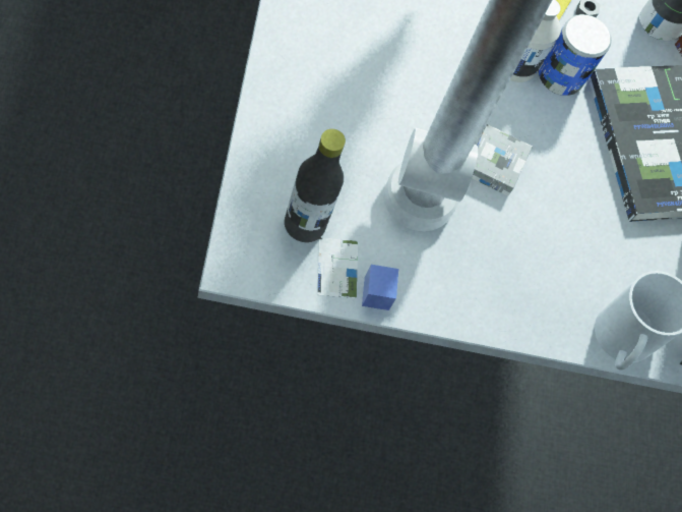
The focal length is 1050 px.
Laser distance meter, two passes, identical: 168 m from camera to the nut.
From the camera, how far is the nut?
168 m can't be right. It looks like about 168cm.
